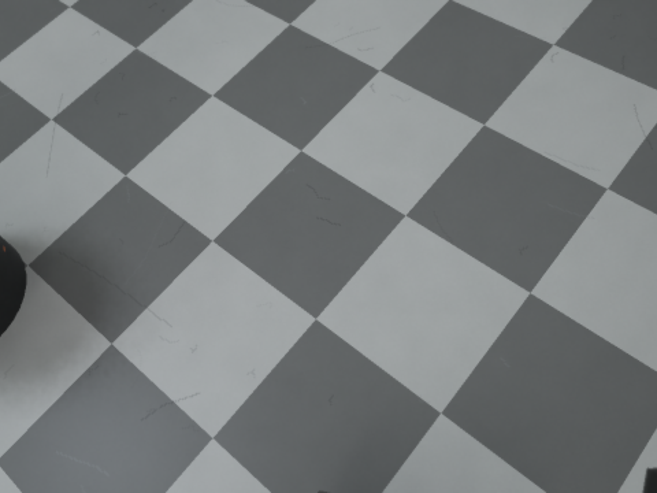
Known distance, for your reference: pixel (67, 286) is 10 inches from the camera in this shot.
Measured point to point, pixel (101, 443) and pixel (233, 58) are 7 inches apart.
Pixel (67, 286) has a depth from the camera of 10 inches.
